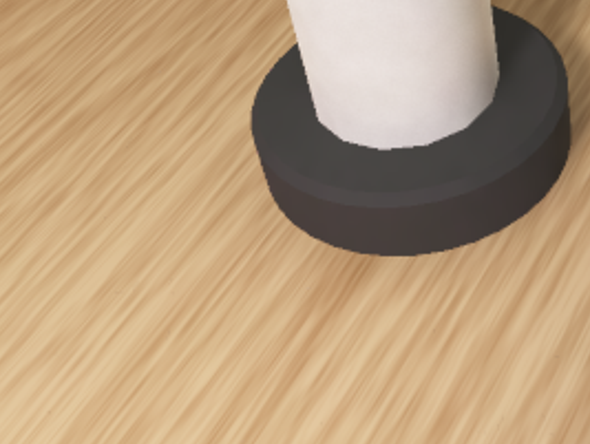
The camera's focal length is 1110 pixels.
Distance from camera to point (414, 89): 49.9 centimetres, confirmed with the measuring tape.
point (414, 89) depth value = 49.9 centimetres
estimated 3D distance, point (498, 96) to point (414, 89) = 5.9 centimetres
